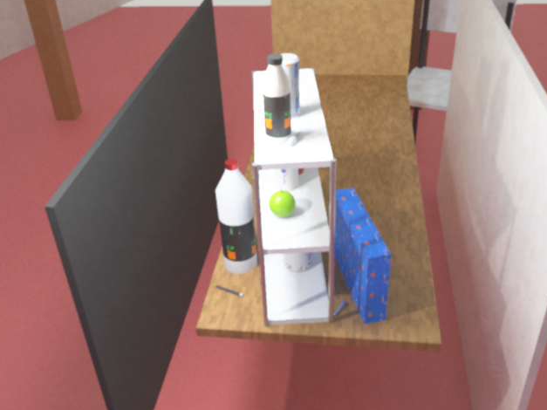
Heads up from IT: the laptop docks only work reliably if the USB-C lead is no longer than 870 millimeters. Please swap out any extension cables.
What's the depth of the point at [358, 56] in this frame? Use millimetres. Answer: Approx. 2598 millimeters.
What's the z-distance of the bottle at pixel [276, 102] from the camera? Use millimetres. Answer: Approx. 1186 millimeters.
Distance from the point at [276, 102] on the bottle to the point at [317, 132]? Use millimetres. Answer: Approx. 133 millimeters.
